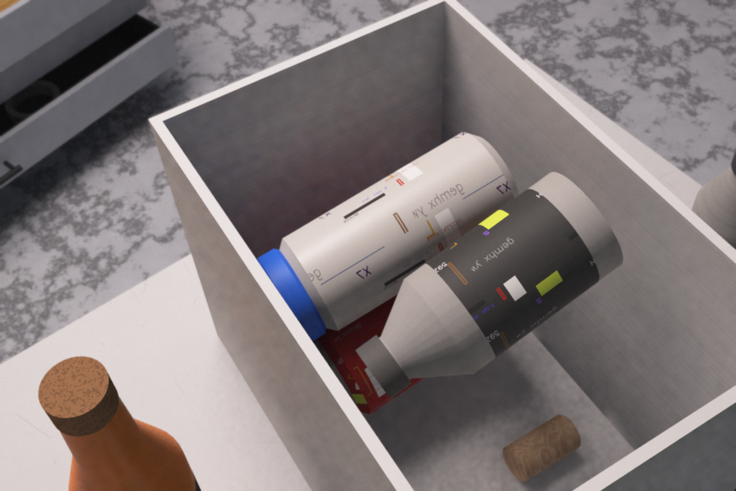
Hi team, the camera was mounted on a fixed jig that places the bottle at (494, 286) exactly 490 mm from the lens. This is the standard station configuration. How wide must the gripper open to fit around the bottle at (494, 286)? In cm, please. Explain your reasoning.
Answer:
Depth = 49.0 cm (your figure)
Opposite edges: (451, 245), (520, 339)
Size in the image = √((520 − 451)² + (339 − 245)²) = 117 px
Focal length ≈ 920 px
Actual size = depth × size in the image ÷ focal length = 49.0 × 117 ÷ 920 = 6.2 cm
